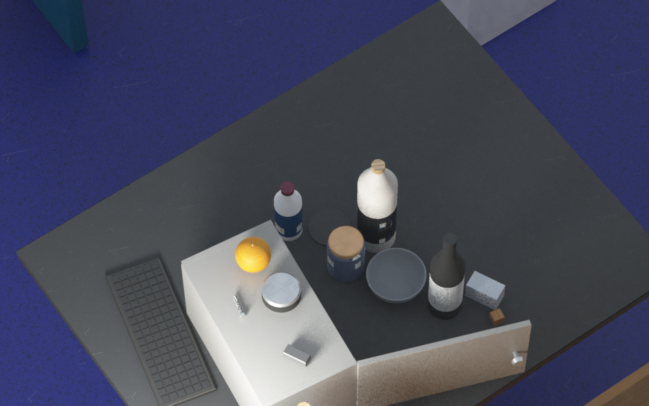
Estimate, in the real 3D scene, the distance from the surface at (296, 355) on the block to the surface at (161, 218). roughly 62 cm
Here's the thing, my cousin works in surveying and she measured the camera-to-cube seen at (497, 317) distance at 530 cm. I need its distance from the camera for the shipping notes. 530 cm
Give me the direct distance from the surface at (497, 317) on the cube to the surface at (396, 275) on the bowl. roughly 25 cm
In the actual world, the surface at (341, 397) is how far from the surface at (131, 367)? roughly 49 cm
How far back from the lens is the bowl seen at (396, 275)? roughly 538 cm
